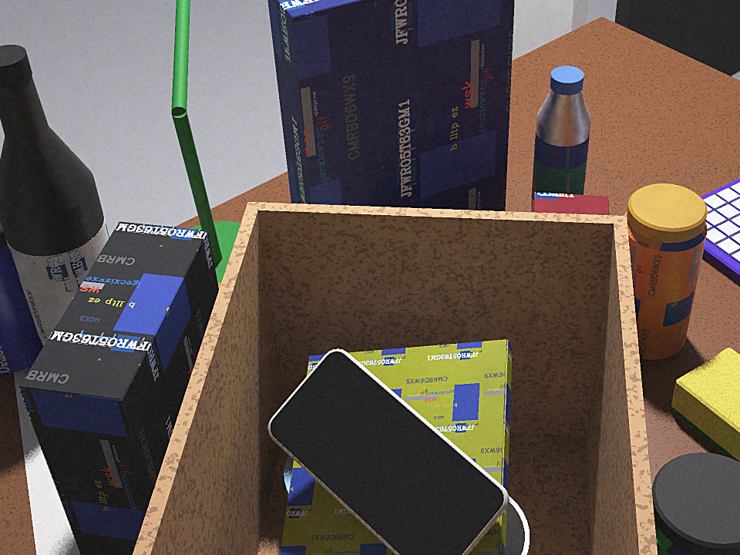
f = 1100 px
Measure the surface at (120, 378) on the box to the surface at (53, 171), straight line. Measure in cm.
22.6cm.
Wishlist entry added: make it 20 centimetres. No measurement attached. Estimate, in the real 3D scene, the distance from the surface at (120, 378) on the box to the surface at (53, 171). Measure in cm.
22.6cm.
